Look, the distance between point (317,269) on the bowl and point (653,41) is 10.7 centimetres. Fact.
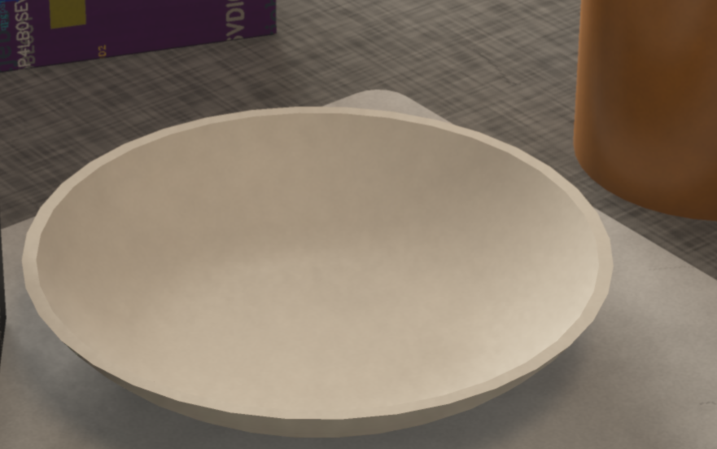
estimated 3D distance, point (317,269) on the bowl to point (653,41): 10.7 centimetres
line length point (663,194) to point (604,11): 5.2 centimetres
